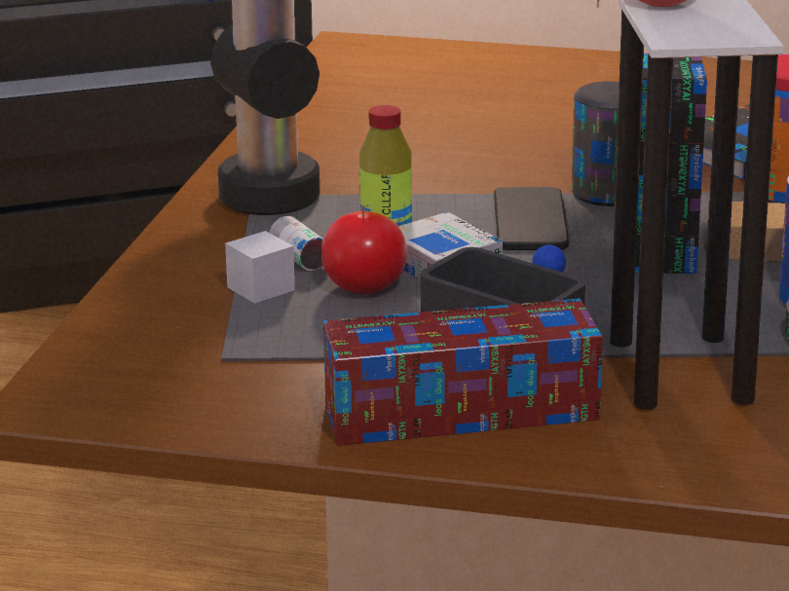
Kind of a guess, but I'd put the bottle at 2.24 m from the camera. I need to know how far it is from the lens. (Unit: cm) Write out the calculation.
Actual size: about 10.3 cm
Edge pixels: (385, 105), (385, 214)
Size in the image = 214 - 105 = 109 px
Focal length: about 1980 px
Depth = focal length * actual size / size in the image = 1980 * 10.3 / 109 = 187.1 cm
